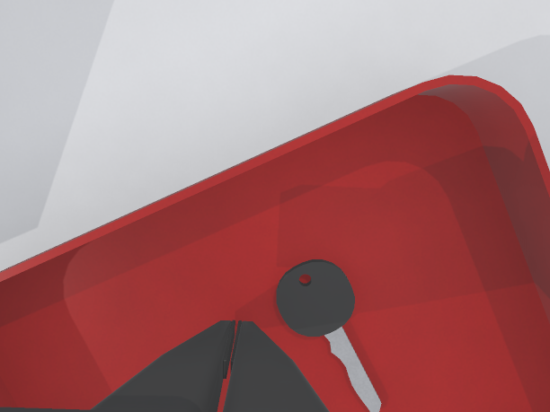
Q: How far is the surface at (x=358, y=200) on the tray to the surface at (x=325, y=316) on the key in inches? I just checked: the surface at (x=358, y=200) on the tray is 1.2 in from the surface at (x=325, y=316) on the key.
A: 1.2 in
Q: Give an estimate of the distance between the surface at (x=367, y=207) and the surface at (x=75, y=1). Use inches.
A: ~3.4 in
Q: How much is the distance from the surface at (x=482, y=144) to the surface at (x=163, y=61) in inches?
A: ~3.1 in
